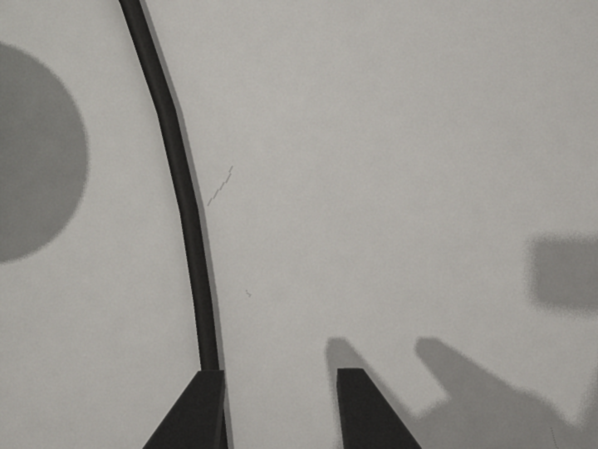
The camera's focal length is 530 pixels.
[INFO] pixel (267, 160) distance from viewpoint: 19.5 cm
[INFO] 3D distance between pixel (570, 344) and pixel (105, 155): 18.6 cm
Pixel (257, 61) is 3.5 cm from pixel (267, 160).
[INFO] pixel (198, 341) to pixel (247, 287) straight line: 2.6 cm
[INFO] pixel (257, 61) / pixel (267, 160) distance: 3.5 cm
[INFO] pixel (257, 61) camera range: 19 cm
